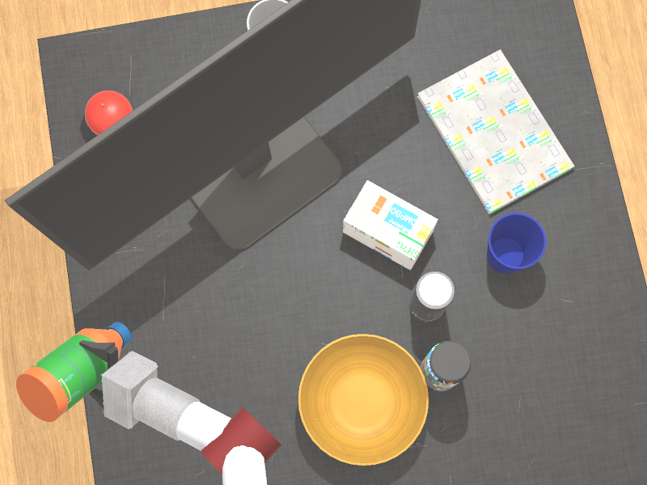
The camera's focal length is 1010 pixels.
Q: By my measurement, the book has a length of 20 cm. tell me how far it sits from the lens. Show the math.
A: Physical size = 20.0 cm (as stated)
Opposite edges: (458, 71), (531, 190)
Apparent size = √((531 - 458)² + (190 - 71)²) = 140 px
Distance from the camera = focal length × physical size / apparent size = 1010 × 20.0 / 140 = 144.3 cm
